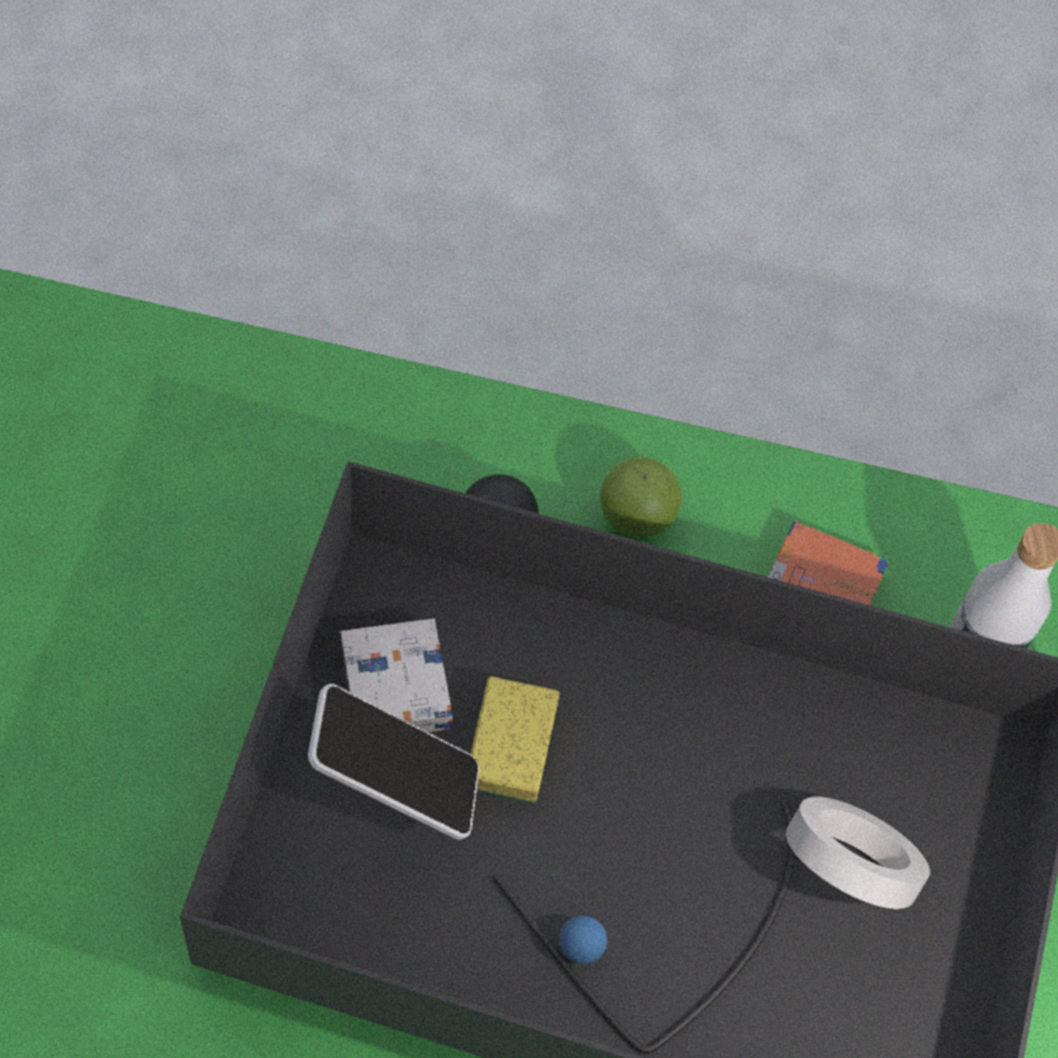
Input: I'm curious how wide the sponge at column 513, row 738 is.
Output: I'd say 0.06 meters.
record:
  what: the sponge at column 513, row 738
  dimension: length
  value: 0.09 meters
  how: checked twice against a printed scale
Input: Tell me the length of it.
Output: No need to estimate: it's 0.09 meters.
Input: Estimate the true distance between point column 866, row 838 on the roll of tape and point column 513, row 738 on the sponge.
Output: It comes to 0.27 meters.
